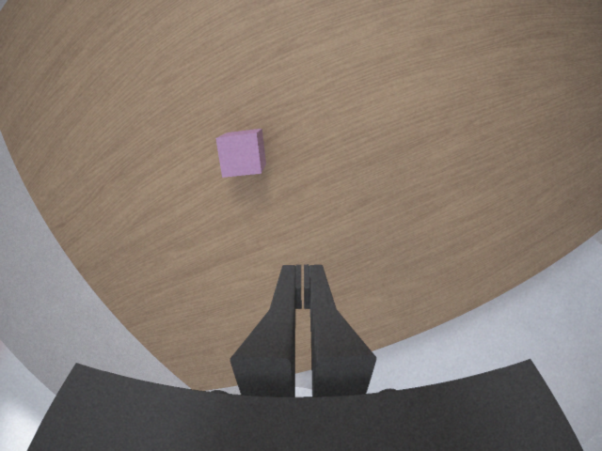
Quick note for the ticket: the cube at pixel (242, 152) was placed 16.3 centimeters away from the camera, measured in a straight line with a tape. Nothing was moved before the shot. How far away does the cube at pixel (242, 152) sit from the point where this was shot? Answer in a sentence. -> You said it's 16.3 centimeters.
